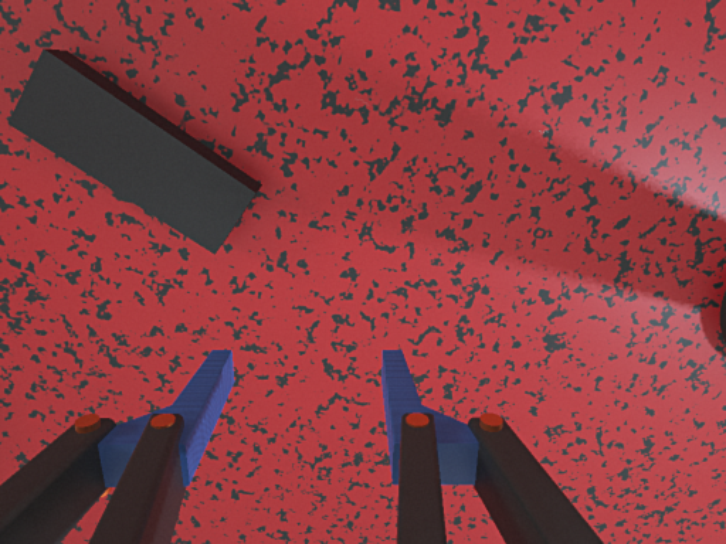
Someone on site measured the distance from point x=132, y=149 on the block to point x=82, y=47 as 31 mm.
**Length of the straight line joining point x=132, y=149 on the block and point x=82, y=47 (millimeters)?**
31 mm.

